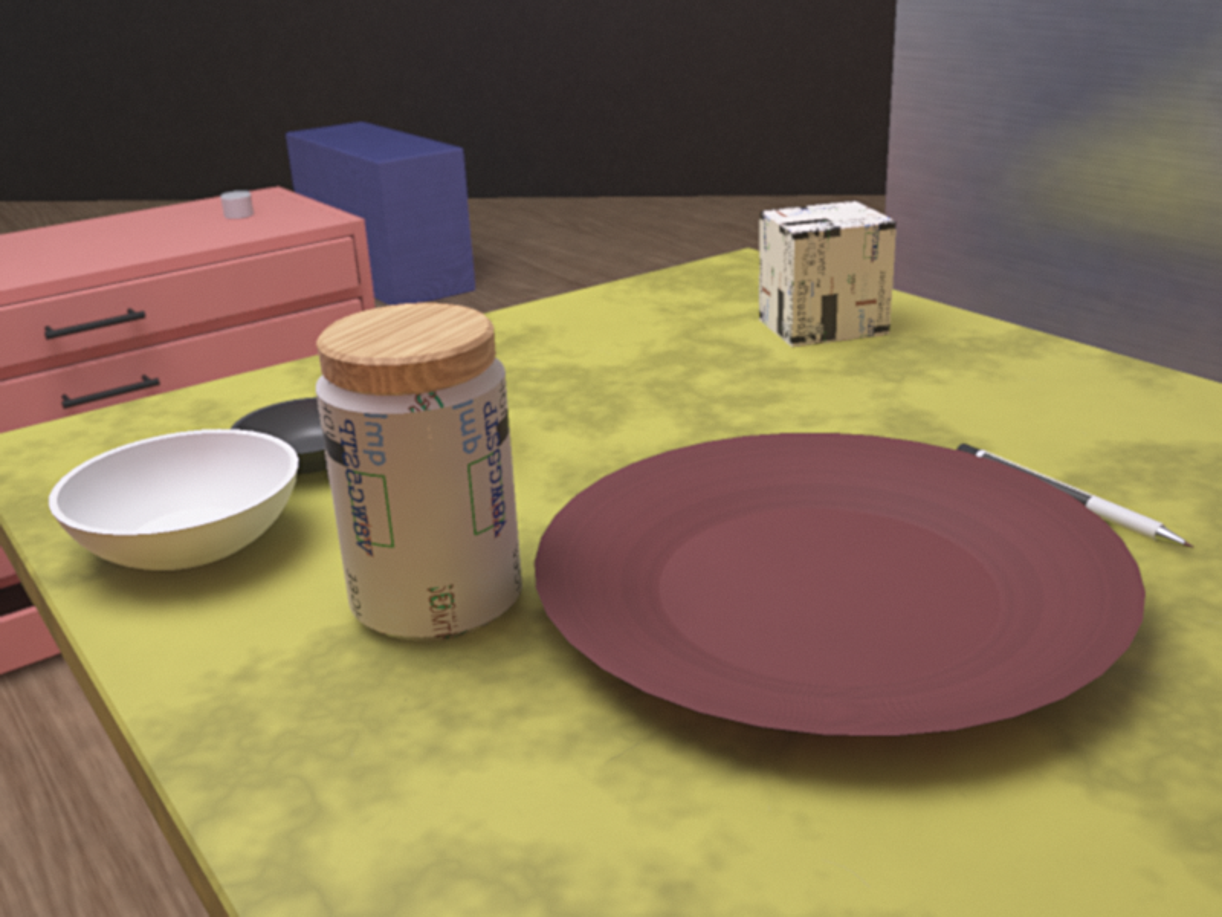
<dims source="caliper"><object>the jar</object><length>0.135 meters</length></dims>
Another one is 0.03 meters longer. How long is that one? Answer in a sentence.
That would be 0.165 meters.

